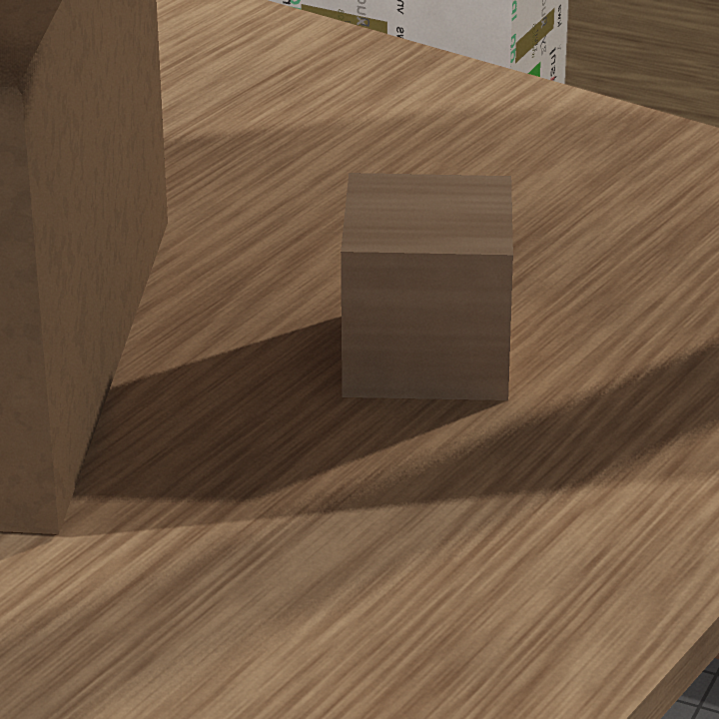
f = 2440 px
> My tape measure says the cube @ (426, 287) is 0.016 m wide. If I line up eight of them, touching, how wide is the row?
It works out to 0.128 m.
